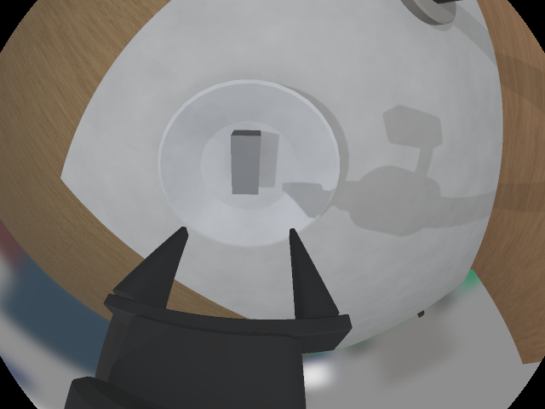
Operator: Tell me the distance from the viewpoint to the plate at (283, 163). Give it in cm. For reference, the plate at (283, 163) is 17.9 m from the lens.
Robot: About 17.9 centimeters, going by the photo. Is 17.9 m a typo?
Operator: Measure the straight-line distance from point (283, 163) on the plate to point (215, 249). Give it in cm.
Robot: Estimated: 14.4 centimeters.
